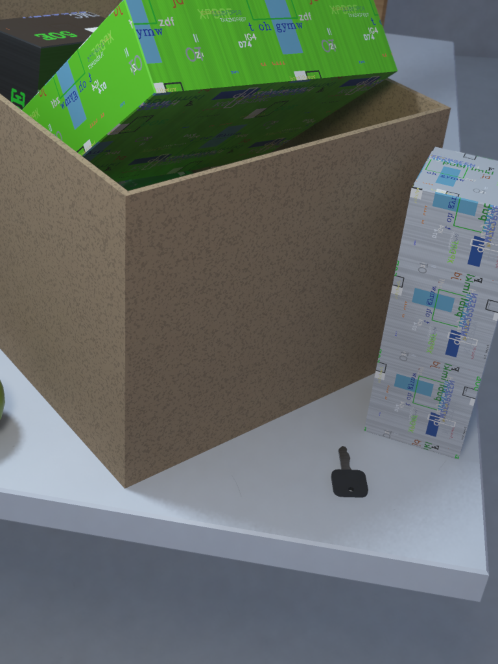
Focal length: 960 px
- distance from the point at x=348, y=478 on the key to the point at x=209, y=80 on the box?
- 11.2 inches
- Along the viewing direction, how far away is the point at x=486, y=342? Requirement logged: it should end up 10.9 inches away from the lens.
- 24.8 inches
